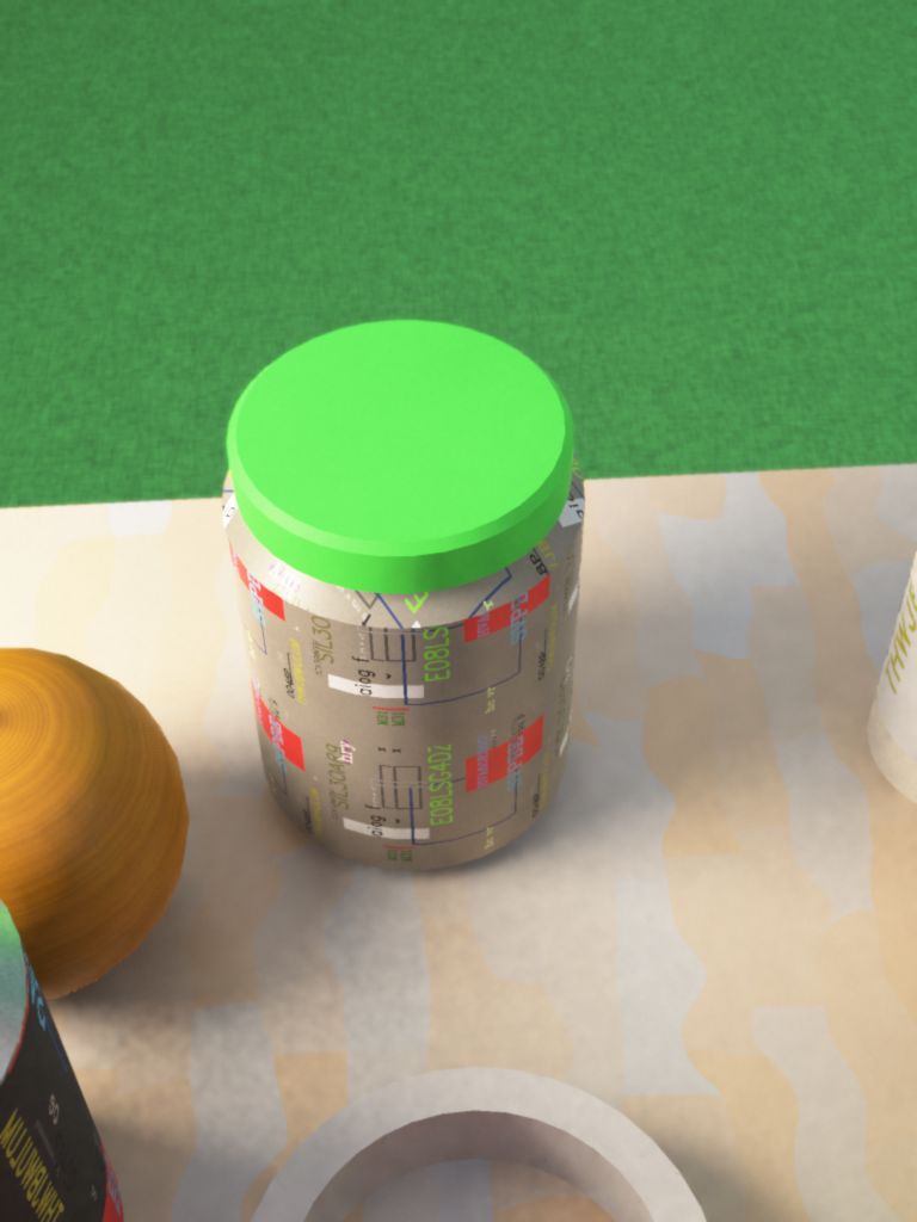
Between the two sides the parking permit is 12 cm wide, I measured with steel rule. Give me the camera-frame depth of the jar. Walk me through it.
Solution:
Real size: about 7.6 cm
Edge pixels: (235, 595), (578, 595)
Apparent size = 578 - 235 = 343 px
Focal length: about 1660 px
Depth = focal length * real size / apparent size = 1660 * 7.6 / 343 = 36.8 cm
